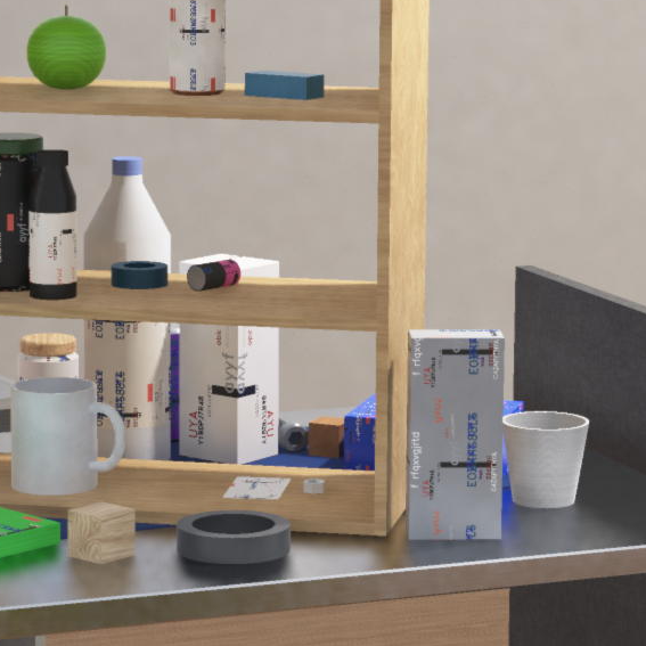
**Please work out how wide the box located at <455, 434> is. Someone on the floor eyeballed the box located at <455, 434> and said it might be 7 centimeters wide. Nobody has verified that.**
approximately 9 centimeters

